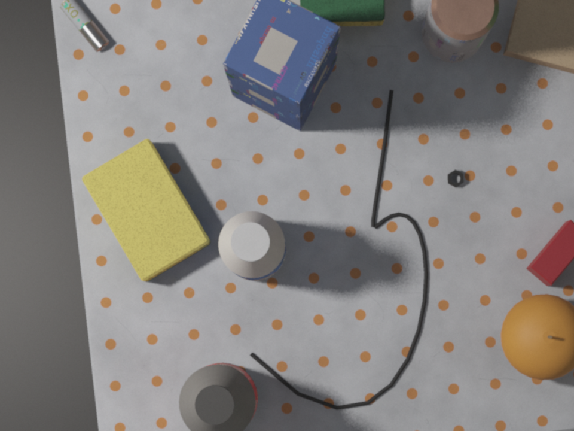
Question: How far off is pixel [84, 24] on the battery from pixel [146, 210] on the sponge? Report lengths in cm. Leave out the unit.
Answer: 17

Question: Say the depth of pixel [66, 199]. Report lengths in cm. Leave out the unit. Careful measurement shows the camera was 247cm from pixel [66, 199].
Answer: 247

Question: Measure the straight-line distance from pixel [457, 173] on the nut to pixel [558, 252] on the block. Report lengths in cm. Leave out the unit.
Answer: 11

